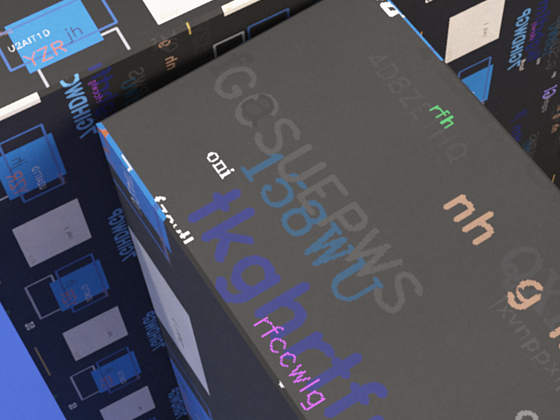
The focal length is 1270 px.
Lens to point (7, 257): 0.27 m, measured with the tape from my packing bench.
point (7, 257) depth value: 0.27 m
